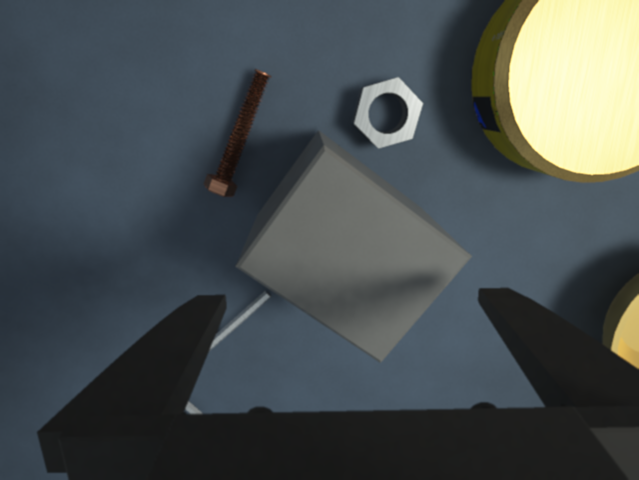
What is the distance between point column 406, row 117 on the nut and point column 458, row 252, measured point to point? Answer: 75 millimetres
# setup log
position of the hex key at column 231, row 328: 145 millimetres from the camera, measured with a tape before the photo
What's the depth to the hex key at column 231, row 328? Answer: 145 millimetres
